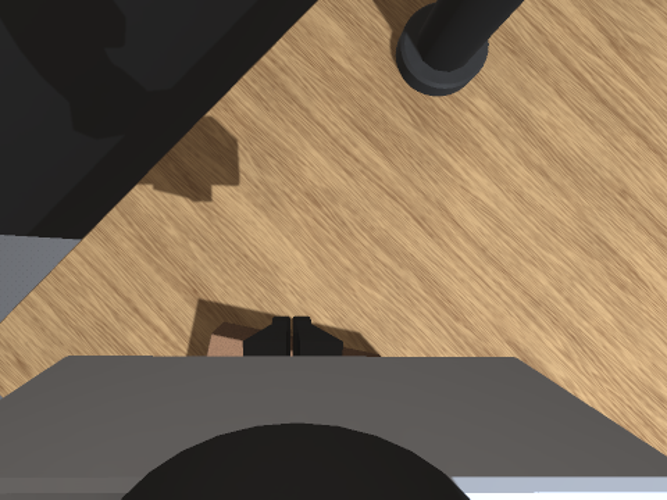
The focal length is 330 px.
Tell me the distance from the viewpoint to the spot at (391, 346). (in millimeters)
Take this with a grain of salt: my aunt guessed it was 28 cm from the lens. 361 mm
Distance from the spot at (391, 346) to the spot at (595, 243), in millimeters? 244 mm
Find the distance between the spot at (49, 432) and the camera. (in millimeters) 54 mm
